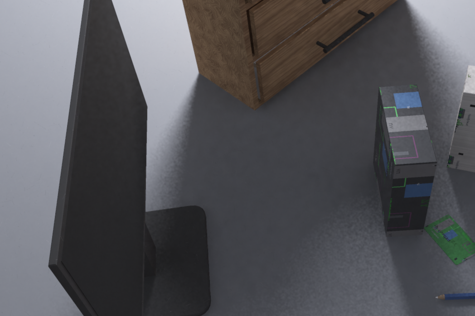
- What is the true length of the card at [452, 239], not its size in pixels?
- Estimated 8.2 cm.
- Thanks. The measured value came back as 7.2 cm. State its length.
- 7.2 cm.
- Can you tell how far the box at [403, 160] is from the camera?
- 79.8 cm from the camera.
